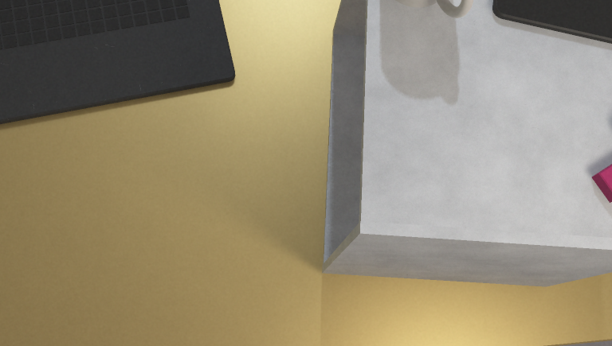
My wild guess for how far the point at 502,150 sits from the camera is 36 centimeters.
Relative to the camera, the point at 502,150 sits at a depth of 61 centimeters.
